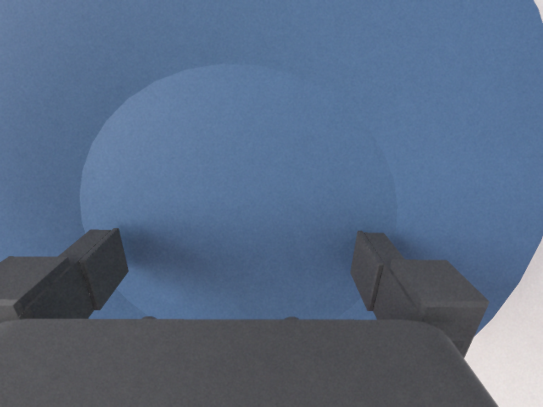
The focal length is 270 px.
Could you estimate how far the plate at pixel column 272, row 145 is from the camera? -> 101 millimetres.
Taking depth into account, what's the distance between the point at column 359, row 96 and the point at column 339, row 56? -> 15 millimetres.
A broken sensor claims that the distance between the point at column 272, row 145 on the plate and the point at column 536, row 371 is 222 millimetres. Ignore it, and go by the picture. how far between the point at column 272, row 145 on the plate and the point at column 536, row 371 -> 208 millimetres.
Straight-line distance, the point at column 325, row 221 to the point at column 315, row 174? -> 22 millimetres.
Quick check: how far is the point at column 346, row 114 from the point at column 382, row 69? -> 17 millimetres.
